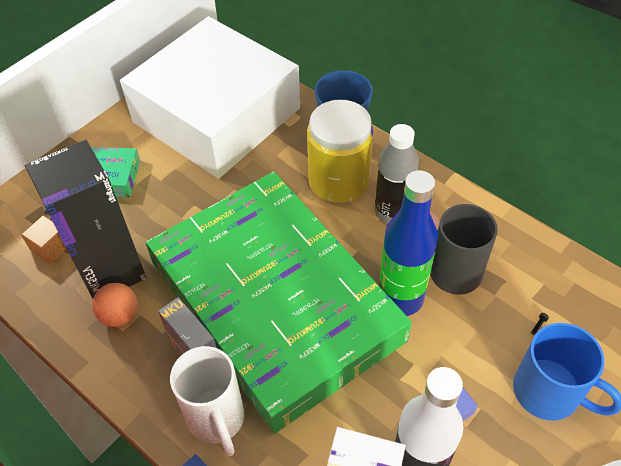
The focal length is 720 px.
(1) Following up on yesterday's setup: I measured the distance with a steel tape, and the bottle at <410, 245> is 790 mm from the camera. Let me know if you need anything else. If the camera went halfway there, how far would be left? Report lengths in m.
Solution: 0.395 m
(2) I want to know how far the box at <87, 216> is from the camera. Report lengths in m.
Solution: 0.806 m
